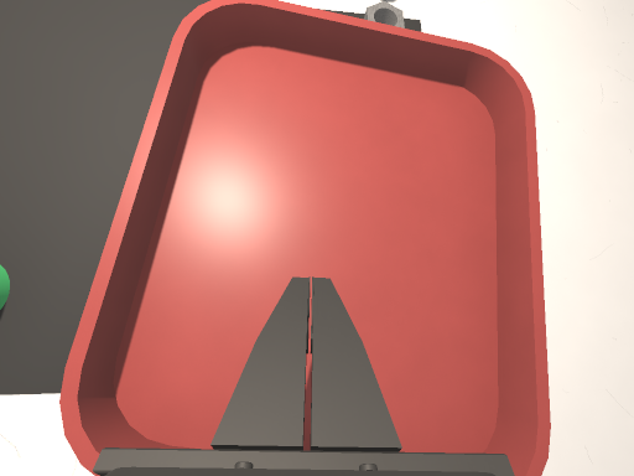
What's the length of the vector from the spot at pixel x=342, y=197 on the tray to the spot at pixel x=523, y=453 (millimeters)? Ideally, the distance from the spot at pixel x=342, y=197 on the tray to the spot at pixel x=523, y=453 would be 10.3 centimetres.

193 millimeters

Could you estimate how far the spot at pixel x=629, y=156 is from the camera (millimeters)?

269 millimeters

